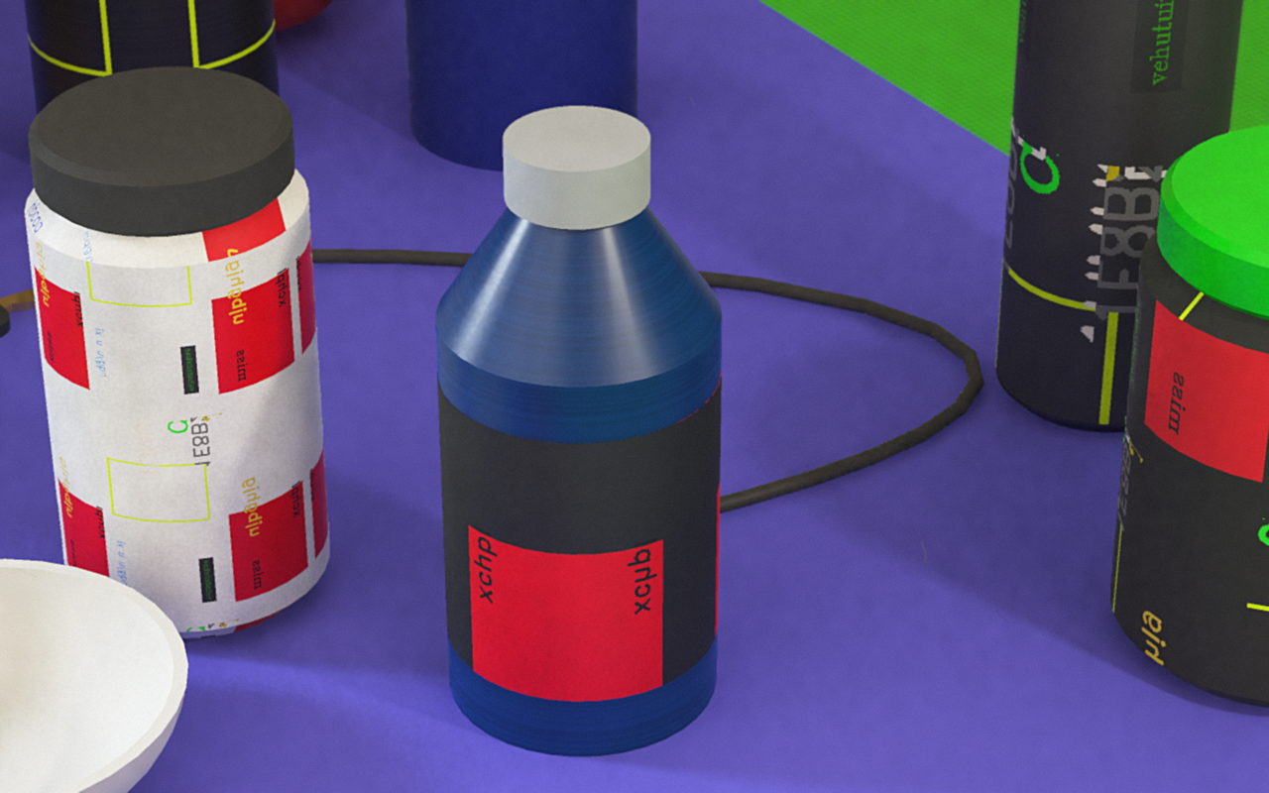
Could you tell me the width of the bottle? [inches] 2.3in.
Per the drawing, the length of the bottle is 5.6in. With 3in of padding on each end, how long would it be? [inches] 11.6in.
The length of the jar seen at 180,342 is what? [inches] 5.1in.
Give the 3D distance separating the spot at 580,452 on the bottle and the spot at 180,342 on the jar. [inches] 3.7in.
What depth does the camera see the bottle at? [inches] 25.6in.
